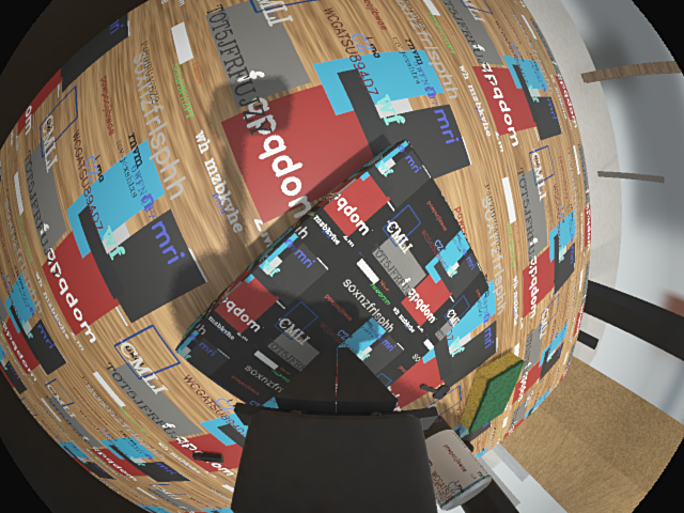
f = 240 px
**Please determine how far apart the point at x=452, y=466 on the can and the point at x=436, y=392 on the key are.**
0.094 meters

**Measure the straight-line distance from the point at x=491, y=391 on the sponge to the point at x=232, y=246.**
0.326 meters

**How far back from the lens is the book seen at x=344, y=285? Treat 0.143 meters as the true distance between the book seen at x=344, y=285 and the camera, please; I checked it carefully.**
0.143 meters

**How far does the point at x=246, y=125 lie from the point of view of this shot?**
0.136 meters

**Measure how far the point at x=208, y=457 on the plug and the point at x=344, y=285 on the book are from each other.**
0.265 meters

